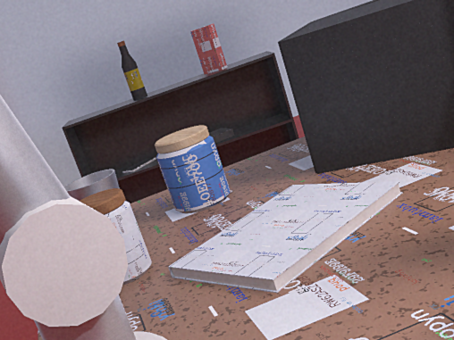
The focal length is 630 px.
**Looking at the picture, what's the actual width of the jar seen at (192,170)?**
8.4 centimetres.

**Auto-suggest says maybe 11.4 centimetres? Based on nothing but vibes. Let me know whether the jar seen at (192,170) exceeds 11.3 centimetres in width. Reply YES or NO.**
NO.

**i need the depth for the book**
67.9 centimetres.

